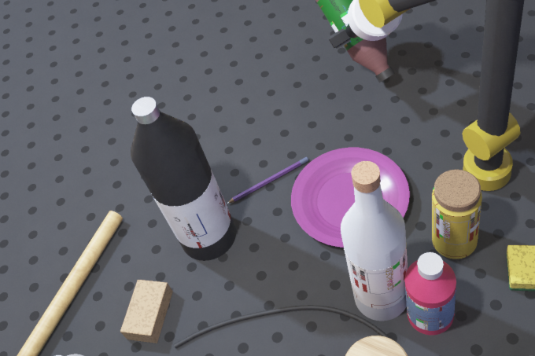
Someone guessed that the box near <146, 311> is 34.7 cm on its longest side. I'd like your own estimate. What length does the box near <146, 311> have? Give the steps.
Depth ≈ 98.5 cm
Endpoints: (137, 340), (155, 281)
Size in pixels = √((155 - 137)² + (340 - 281)²) = 62 px
Focal length ≈ 690 px
Real size = depth × size in pixels / focal length = 98.5 × 62 / 690 = 8.9 cm
